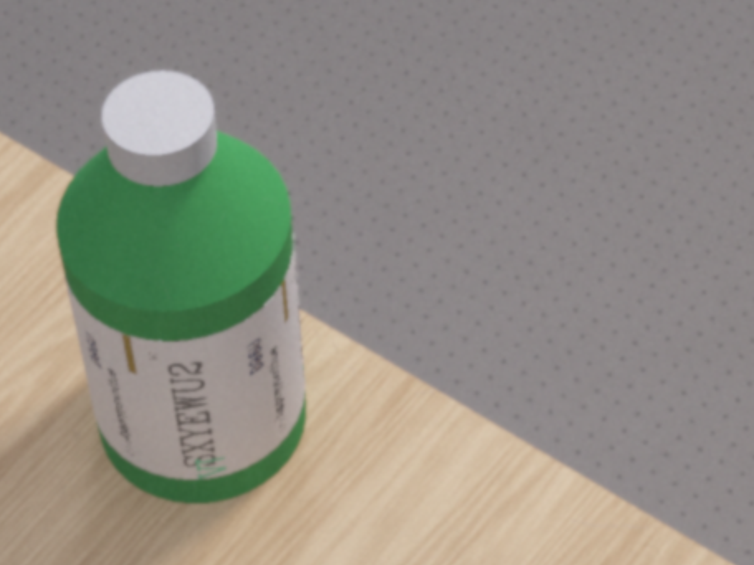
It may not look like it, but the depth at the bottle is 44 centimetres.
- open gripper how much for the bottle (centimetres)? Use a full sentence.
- The bottle has a width of 5 centimetres.
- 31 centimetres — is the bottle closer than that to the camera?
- Nope
